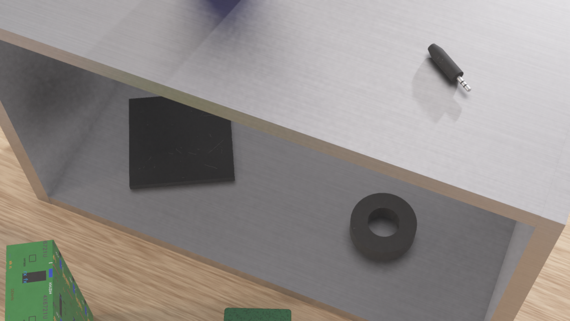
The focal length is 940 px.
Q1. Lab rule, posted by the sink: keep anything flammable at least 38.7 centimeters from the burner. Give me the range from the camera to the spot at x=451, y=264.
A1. 92.5 centimeters.

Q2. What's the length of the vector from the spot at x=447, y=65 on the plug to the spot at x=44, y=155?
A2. 44.5 centimeters.

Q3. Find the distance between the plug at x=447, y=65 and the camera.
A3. 67.2 centimeters.

